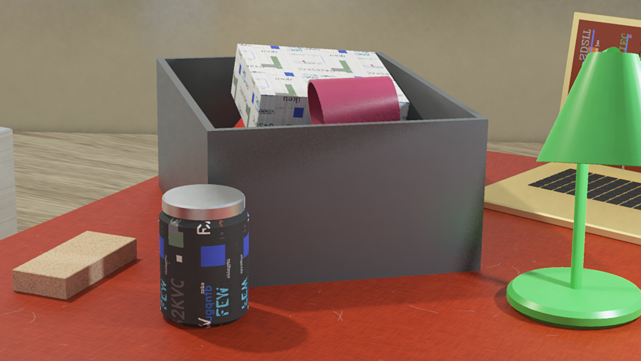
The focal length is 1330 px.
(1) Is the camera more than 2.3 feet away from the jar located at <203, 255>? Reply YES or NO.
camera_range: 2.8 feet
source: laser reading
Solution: YES
